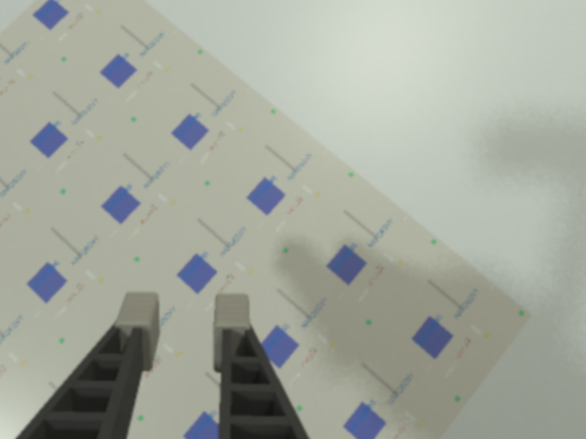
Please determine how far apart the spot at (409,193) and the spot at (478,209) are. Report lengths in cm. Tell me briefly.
About 3.4 centimeters, straight-line.
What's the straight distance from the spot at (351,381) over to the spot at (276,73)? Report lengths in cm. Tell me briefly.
Just about 15.8 centimeters.
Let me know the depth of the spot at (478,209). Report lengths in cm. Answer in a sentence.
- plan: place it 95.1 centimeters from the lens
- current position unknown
The camera is 30.2 centimeters from the spot at (478,209).
